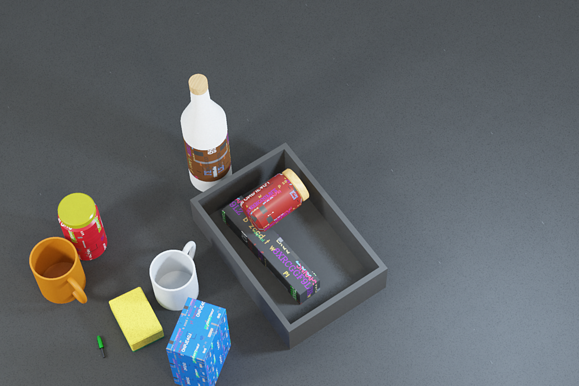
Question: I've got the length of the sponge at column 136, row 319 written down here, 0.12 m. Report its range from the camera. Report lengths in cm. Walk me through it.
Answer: True span = 12.0 cm (from the question)
Opposite edges: (124, 294), (149, 344)
Apparent span = sqrt((149 - 124)^2 + (344 - 294)^2) = 56 px
Focal length: about 1340 px
Depth = focal length * true span / apparent span = 1340 * 12.0 / 56 = 287.1 cm
